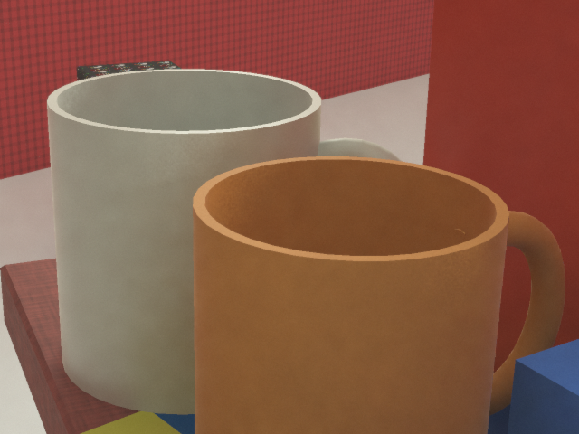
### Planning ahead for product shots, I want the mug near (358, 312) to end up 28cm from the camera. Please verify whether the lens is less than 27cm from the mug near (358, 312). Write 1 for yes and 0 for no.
1

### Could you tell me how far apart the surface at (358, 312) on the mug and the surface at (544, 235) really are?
approximately 9cm

